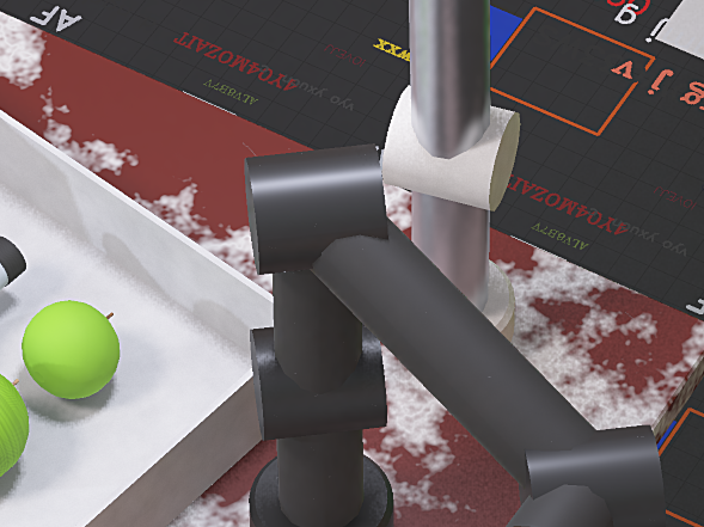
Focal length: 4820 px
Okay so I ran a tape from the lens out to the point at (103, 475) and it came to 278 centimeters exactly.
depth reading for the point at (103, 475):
278 centimeters
